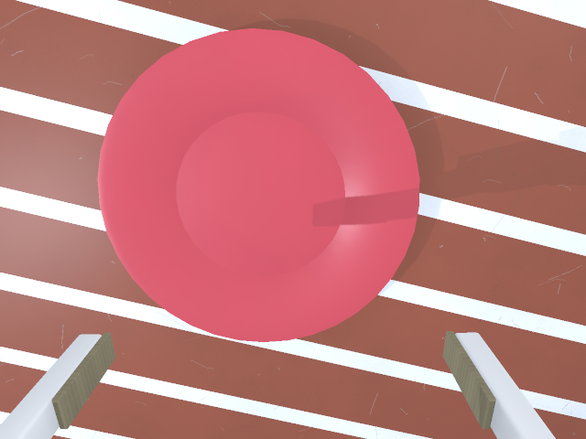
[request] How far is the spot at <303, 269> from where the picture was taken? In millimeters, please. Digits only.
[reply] 194
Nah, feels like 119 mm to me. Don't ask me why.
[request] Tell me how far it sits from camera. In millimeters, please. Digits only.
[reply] 194
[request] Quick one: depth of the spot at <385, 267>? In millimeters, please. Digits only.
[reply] 182
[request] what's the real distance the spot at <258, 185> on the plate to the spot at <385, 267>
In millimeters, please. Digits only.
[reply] 74
